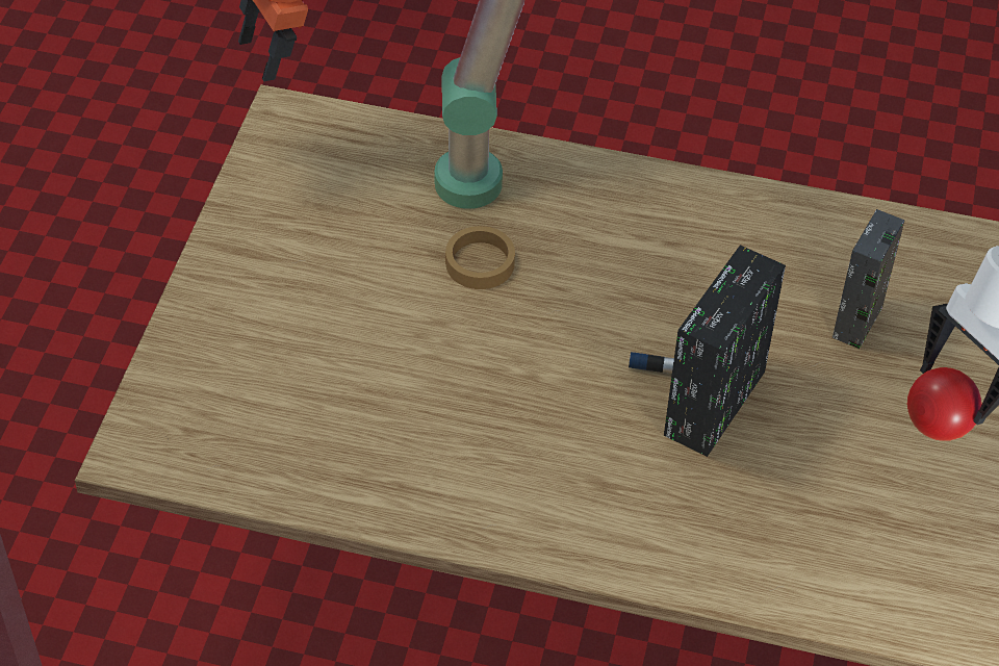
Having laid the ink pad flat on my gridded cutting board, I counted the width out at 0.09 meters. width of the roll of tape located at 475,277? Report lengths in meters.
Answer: about 0.09 meters
